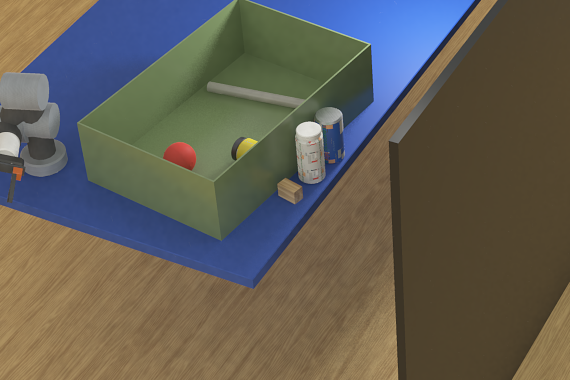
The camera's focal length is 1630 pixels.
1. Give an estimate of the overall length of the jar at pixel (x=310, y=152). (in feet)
My estimate is 0.5 ft.
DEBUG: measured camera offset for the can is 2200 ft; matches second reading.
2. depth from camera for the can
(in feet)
That 2200 ft doesn't fit this picture. I'd estimate 12.2 ft.
